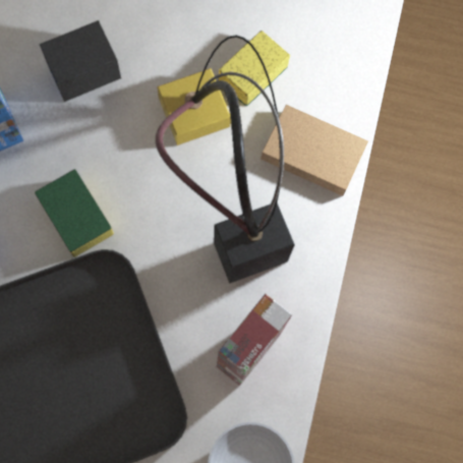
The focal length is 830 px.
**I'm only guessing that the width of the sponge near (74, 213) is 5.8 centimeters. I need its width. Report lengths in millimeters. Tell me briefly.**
Roughly 65 millimeters.

